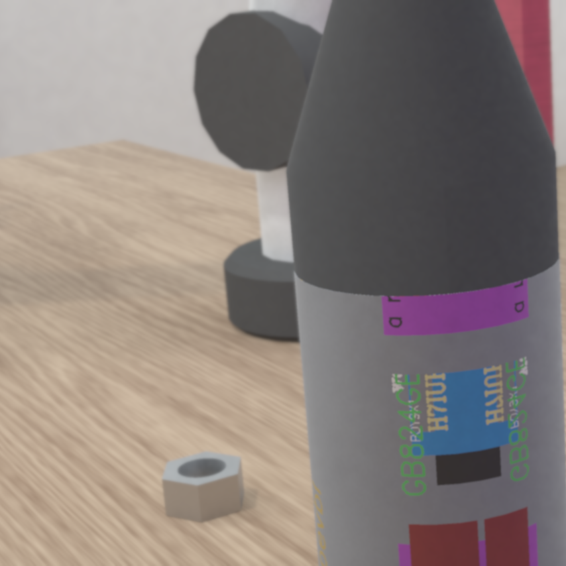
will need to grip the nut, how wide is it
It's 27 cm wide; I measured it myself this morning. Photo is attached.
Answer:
That 27 cm doesn't fit this picture. I'd estimate 27 millimeters.
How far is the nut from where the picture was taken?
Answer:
446 millimeters
